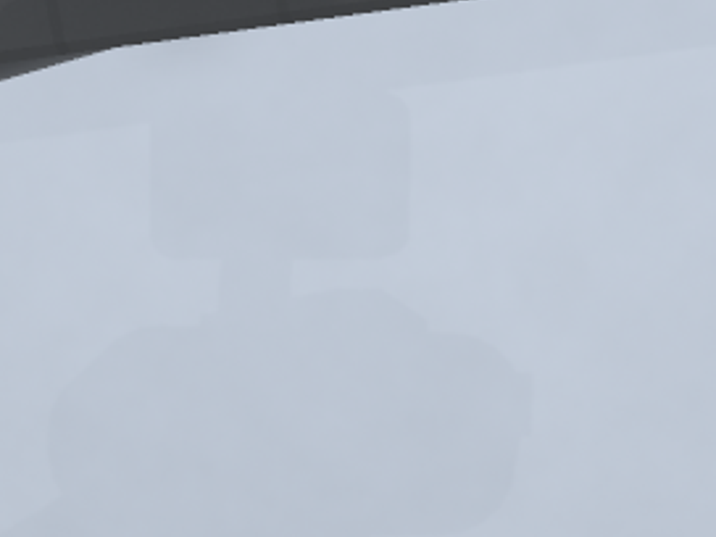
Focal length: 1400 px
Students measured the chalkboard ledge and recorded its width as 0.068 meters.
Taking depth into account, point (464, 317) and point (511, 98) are 0.173 meters apart.
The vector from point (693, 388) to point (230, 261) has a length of 0.371 meters.
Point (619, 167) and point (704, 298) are 0.123 meters apart.
